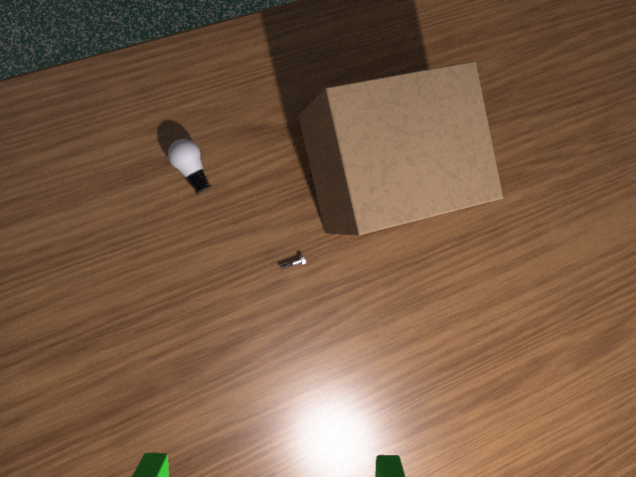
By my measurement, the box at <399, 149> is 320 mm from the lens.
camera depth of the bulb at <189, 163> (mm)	349
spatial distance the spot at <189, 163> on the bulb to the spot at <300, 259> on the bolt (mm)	109
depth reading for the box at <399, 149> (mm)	320
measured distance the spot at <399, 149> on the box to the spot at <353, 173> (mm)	35
